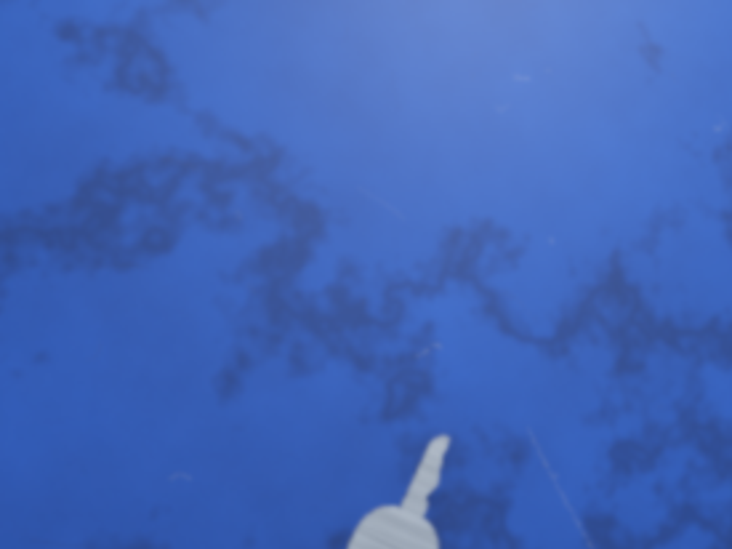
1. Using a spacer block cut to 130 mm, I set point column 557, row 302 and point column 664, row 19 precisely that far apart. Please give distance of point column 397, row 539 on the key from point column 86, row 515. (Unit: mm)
95 mm.
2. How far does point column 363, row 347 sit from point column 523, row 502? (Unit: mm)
77 mm.
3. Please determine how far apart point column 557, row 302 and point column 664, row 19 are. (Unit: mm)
130 mm.
